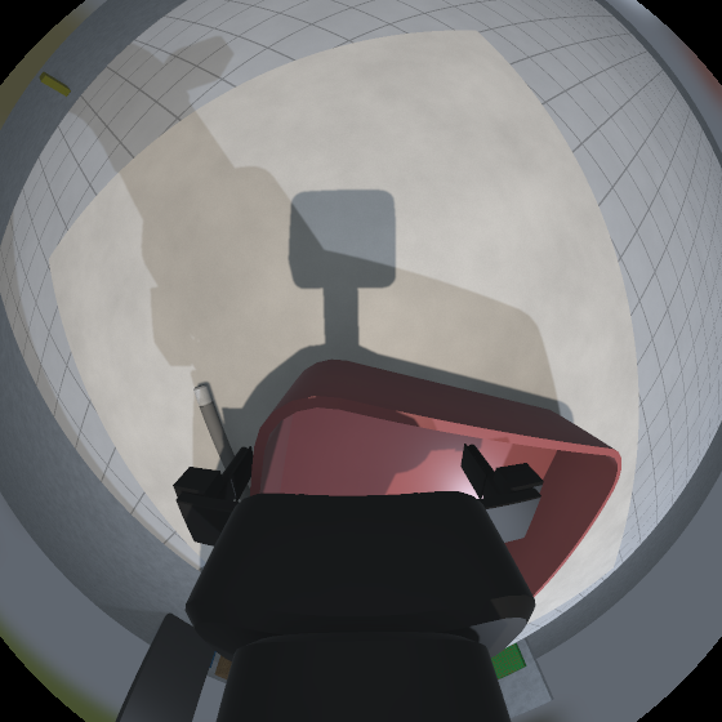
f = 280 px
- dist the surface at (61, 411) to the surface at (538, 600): 22.1 inches
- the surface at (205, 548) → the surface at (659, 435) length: 17.9 inches
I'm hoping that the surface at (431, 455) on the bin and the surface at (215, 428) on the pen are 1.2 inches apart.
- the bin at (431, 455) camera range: 6.2 inches
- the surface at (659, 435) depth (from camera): 6.7 inches
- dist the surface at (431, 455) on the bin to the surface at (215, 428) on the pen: 5 inches
